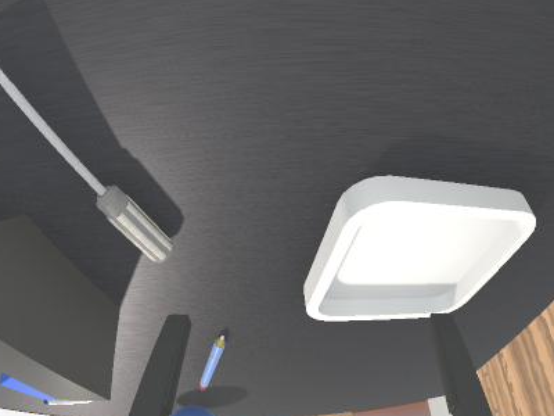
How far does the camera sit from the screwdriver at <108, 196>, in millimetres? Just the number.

150

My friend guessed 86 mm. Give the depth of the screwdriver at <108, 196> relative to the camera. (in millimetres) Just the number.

150

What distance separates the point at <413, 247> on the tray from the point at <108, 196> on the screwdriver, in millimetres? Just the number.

150

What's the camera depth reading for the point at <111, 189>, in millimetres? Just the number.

152

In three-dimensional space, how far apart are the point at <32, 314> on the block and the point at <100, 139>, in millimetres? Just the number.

90

